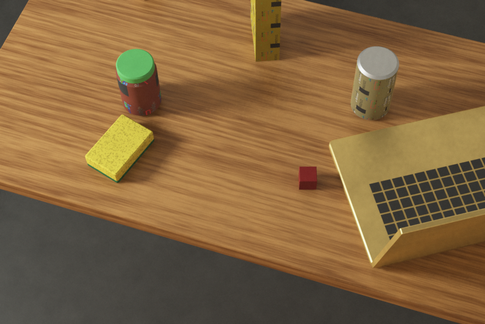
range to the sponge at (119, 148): 1.44 m
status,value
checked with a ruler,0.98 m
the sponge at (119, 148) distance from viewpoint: 0.98 m
